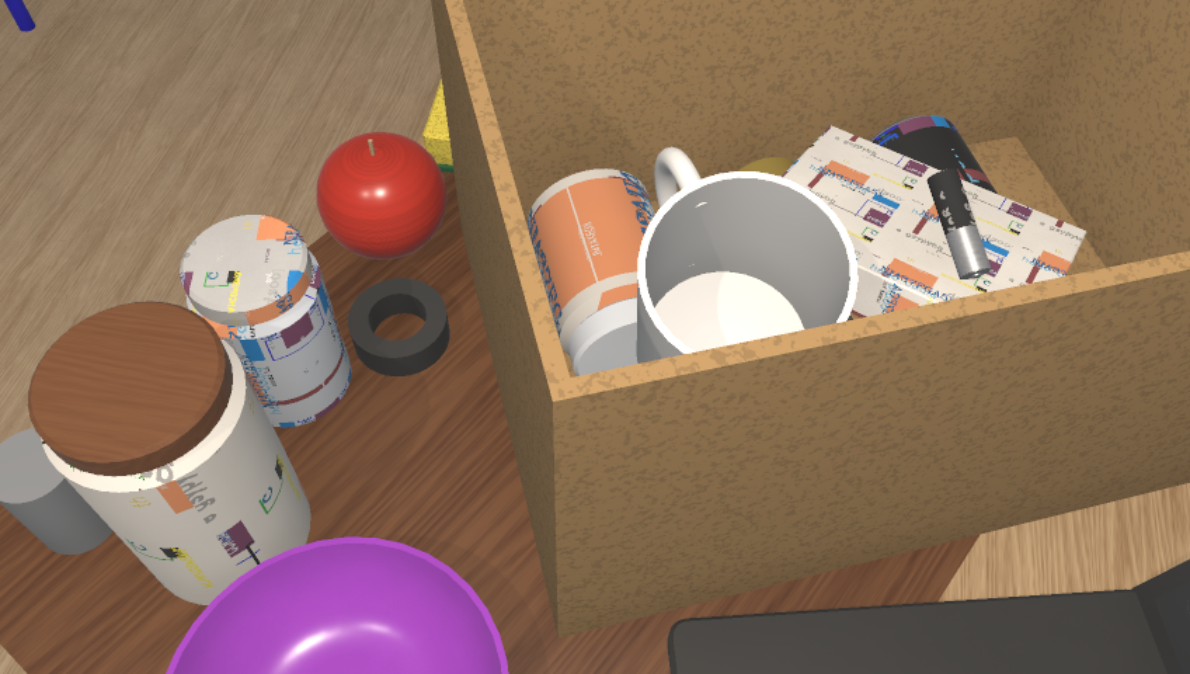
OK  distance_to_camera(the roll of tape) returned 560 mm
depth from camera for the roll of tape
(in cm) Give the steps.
Distance from the camera ~ 56.0 cm (your figure)
No estimate is needed, so the answer is 56.0 cm.
